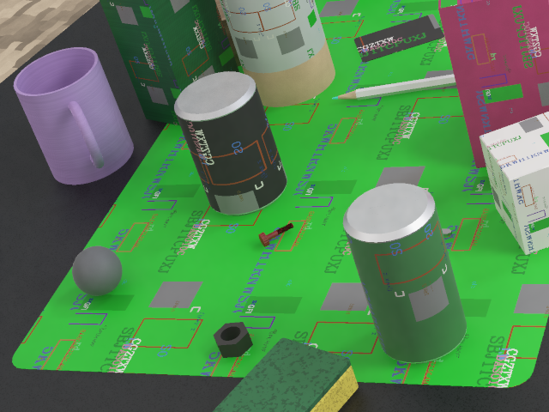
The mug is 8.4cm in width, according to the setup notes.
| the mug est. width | 8.4cm. |
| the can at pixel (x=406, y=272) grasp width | 6.4cm. |
